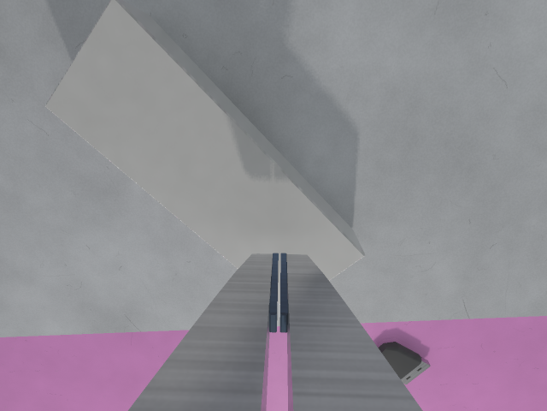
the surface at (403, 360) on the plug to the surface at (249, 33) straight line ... 8 inches
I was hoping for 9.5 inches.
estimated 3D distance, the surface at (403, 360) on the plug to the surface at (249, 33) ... 8 inches
